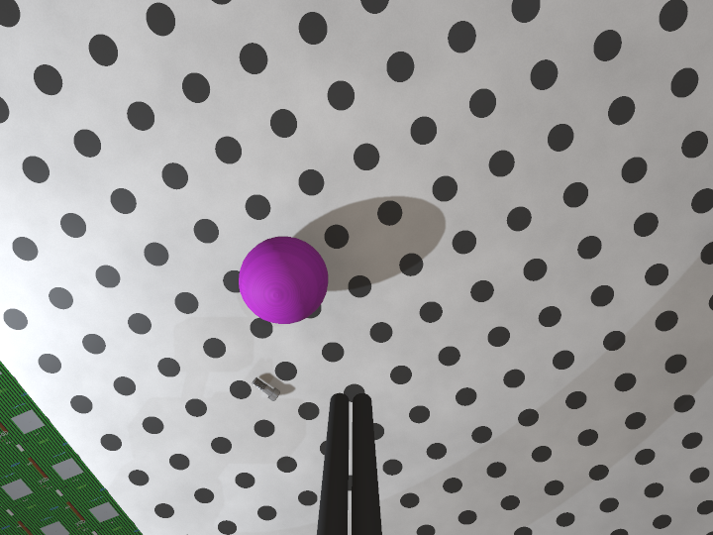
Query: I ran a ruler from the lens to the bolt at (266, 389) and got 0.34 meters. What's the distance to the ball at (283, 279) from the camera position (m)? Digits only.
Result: 0.25
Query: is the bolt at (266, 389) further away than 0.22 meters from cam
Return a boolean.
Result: true
